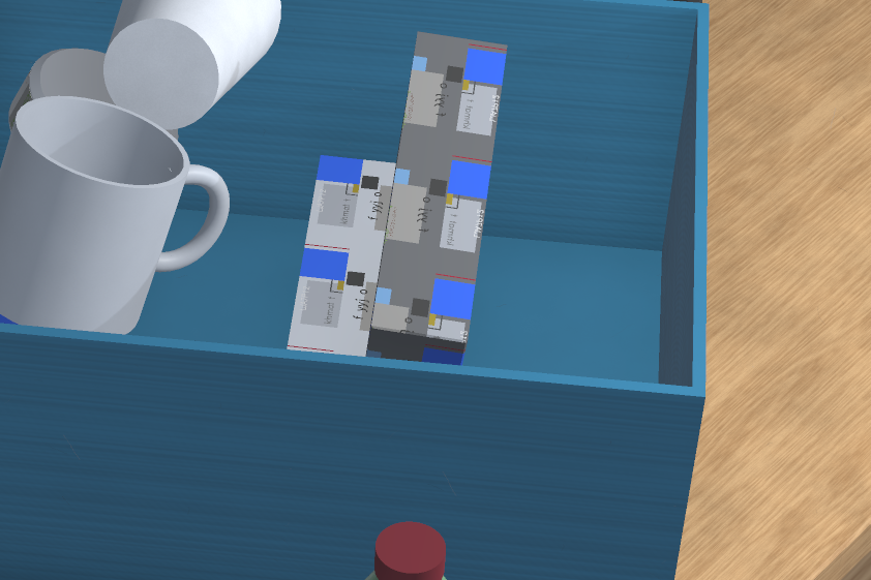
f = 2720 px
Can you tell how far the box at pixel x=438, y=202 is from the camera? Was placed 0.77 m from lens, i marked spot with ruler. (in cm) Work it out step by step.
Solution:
Distance from the camera ~ 77.0 cm (given)
So the depth is 77.0 cm.
